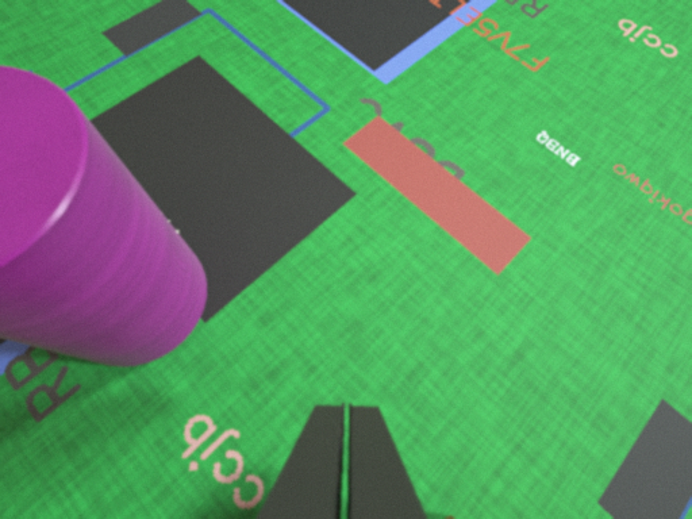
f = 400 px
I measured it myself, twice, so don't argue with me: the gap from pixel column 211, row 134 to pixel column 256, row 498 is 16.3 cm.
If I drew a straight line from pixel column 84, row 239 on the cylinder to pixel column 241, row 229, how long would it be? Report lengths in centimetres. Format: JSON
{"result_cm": 9.4}
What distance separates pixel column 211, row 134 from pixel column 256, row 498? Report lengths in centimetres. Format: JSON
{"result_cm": 16.3}
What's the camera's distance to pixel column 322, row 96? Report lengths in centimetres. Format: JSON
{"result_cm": 21.2}
